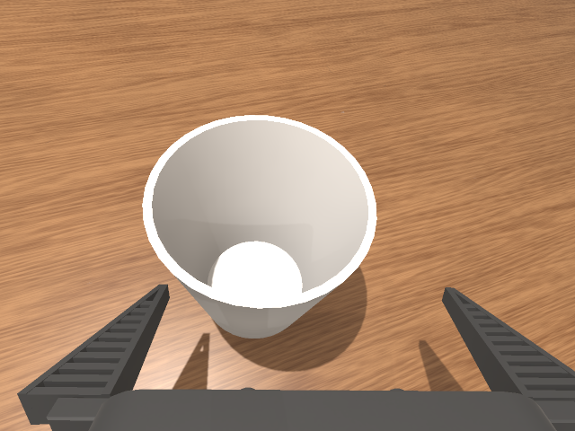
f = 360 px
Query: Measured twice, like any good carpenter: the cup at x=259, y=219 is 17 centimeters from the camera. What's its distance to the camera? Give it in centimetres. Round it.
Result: 17 centimeters
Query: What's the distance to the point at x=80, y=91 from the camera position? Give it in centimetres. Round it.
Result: 23 centimeters
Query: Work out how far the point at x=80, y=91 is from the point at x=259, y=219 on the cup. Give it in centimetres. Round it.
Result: 16 centimeters
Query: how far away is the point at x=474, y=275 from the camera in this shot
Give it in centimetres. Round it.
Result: 19 centimeters
